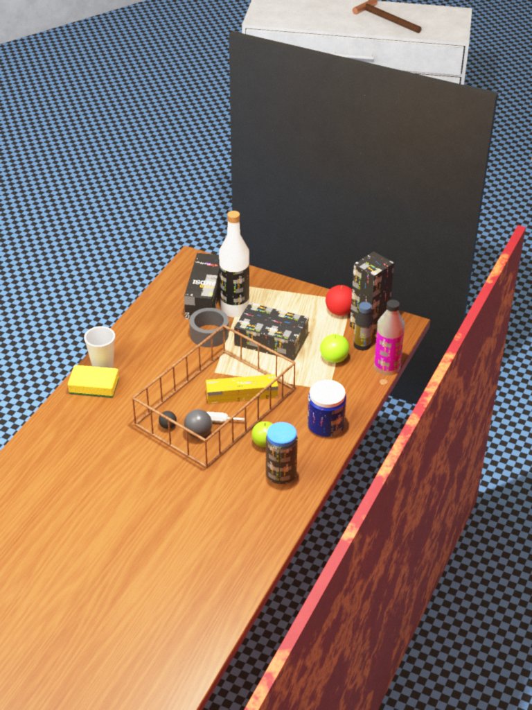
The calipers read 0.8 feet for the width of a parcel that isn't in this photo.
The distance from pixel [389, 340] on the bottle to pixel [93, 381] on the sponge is 2.4 feet.
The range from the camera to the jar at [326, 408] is 9.1 feet.
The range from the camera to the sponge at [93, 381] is 9.6 feet.
